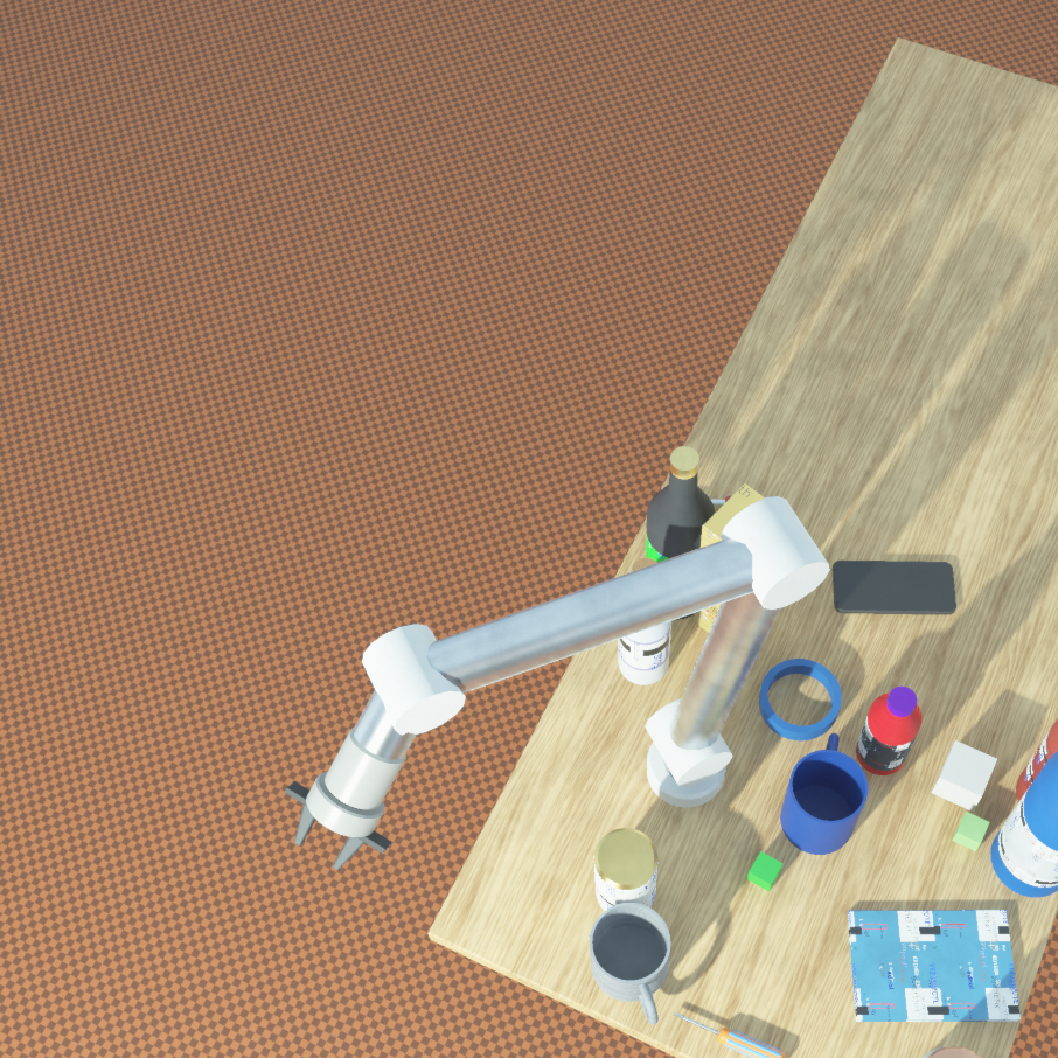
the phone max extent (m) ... 0.15
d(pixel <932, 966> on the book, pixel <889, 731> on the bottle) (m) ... 0.25
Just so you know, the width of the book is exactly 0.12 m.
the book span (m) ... 0.18
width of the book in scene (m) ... 0.12
